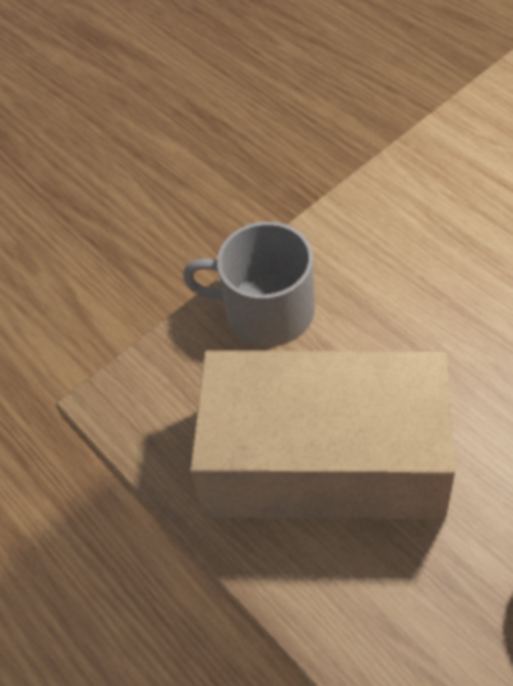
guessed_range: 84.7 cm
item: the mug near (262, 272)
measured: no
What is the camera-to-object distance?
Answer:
91 cm
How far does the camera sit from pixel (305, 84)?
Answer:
205.6 cm
